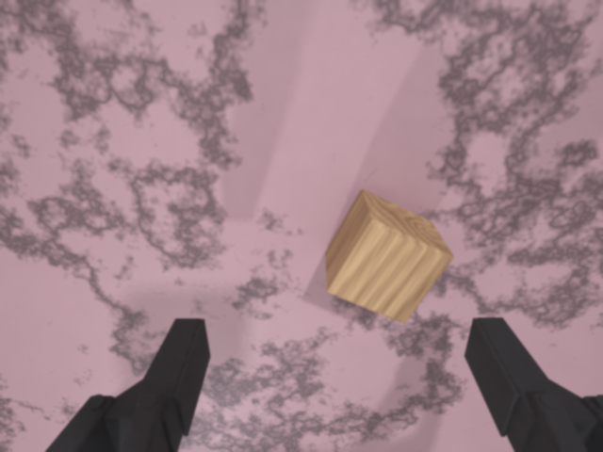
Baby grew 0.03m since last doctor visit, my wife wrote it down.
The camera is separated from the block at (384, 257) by 0.13m.
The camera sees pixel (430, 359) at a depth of 0.19m.
